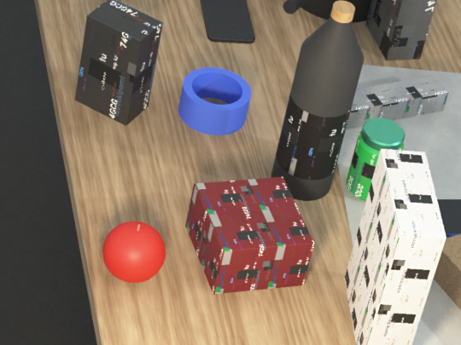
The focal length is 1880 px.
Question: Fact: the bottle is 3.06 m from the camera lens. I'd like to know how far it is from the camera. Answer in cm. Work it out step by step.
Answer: Depth = 306.0 cm, as given
Answer: 306.0 cm
